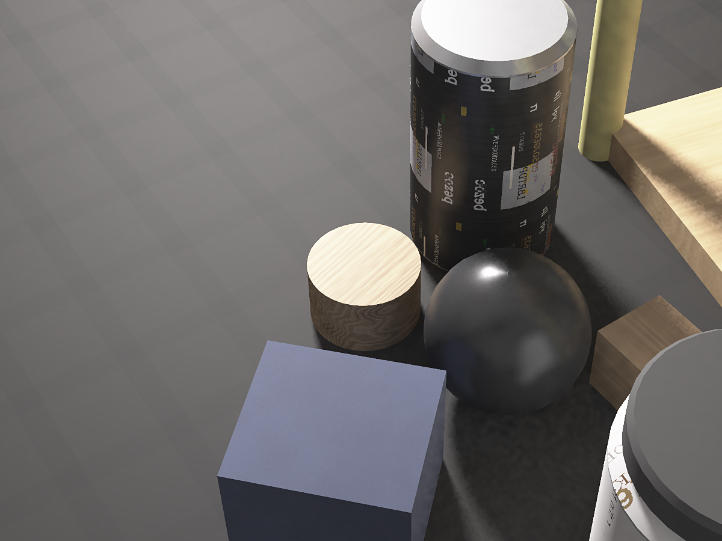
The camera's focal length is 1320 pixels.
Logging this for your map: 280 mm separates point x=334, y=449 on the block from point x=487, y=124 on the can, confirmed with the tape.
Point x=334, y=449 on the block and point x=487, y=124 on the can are 280 mm apart.
